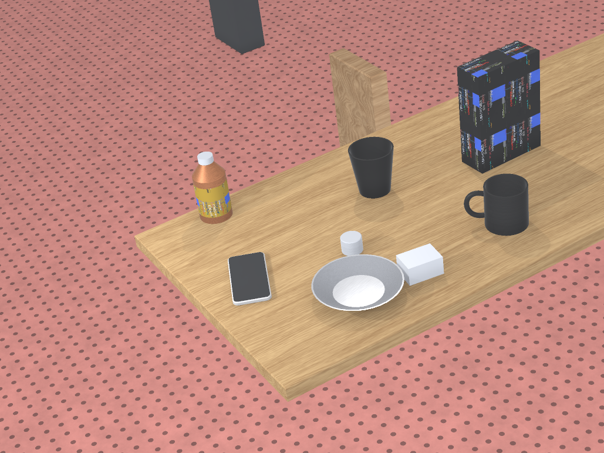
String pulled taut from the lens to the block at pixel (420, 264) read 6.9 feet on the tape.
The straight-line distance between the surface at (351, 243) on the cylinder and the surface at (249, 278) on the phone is 0.6 feet.
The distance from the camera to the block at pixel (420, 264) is 6.9 feet.
